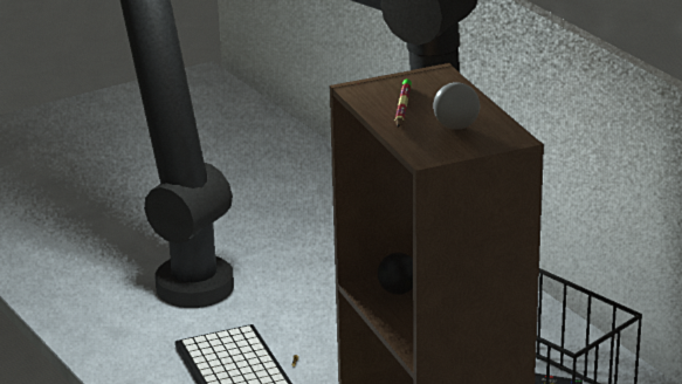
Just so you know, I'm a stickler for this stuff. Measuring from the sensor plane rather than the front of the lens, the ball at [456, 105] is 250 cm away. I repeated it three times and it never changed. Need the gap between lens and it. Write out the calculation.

Depth ≈ 250.0 cm, as given
Answer: 250.0 cm
